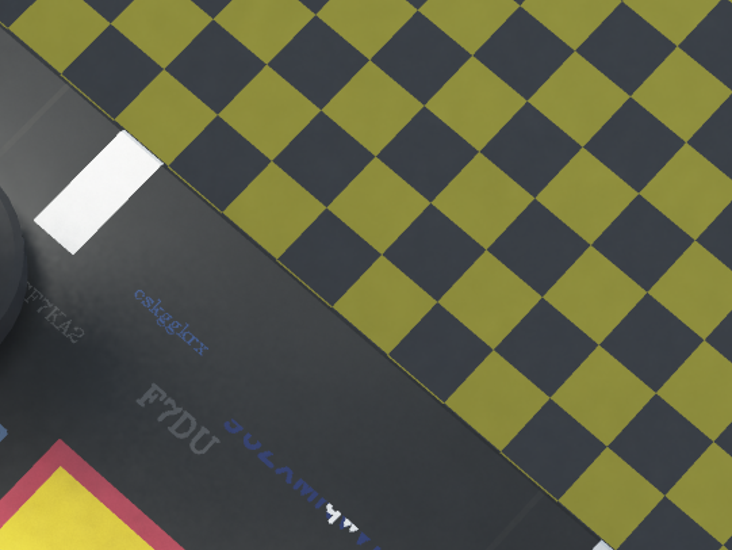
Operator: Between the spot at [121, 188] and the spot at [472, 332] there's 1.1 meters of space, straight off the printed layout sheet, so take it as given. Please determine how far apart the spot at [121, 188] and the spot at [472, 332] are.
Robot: 1.1 meters
